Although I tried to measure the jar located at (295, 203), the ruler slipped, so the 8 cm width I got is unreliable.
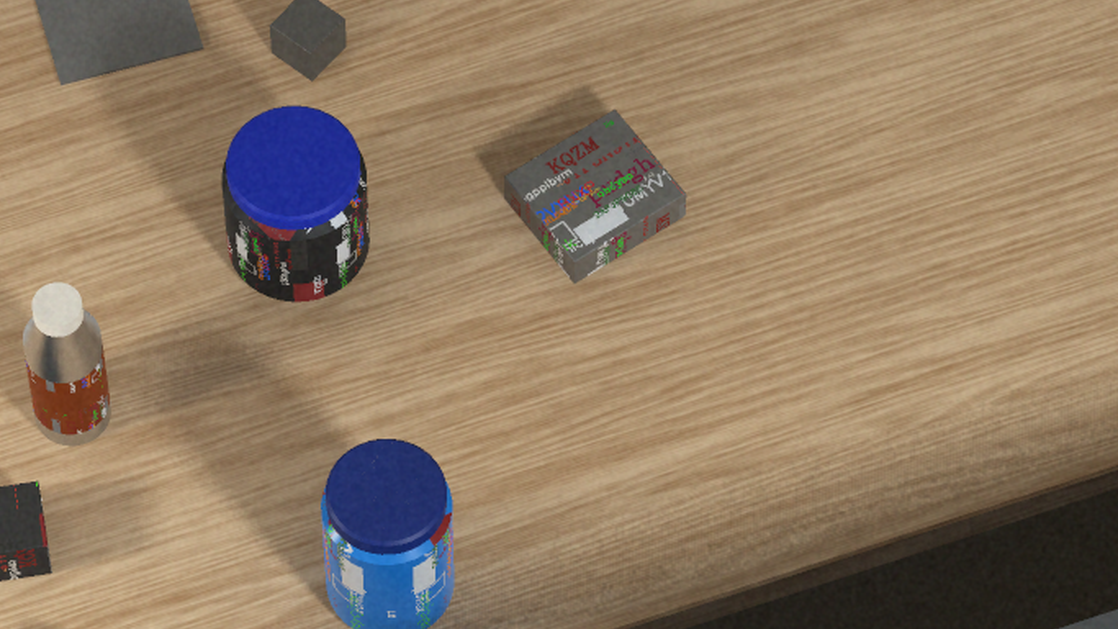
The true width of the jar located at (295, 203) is 9 cm.
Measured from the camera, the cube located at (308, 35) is 353 cm away.
